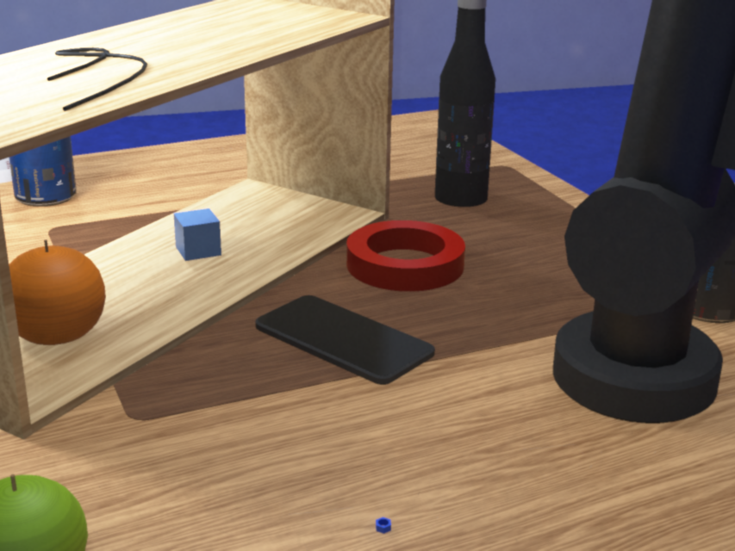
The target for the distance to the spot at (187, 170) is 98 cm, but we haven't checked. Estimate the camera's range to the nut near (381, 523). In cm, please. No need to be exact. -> 71 cm
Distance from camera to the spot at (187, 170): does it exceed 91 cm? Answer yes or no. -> yes
